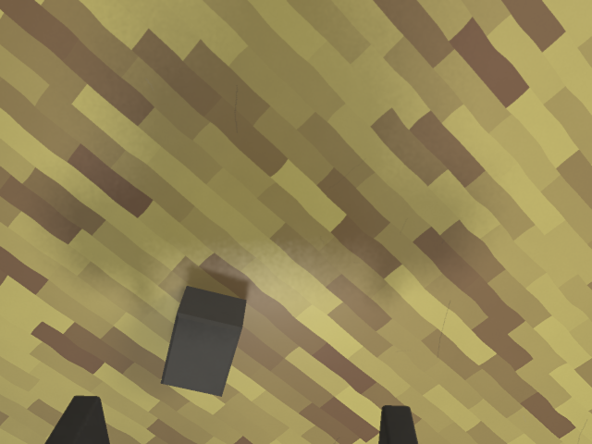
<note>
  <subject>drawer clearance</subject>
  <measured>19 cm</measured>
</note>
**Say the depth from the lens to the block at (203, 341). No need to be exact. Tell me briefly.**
The block at (203, 341) sits 18 cm from the camera.

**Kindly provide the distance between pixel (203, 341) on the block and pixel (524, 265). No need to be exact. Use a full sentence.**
Measured point to point, pixel (203, 341) on the block and pixel (524, 265) are 12 cm apart.

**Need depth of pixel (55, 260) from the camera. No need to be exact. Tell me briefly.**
The z-distance from the camera to pixel (55, 260) is 19 cm.

